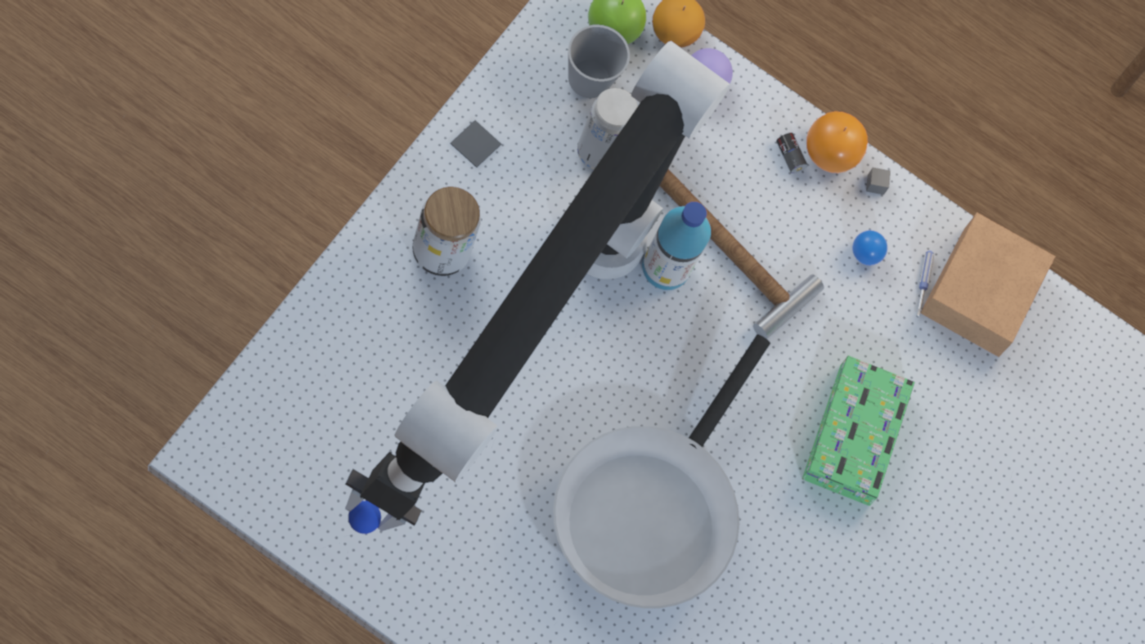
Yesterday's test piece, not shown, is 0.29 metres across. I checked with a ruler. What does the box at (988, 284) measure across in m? 0.13
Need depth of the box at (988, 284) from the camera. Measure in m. 3.3
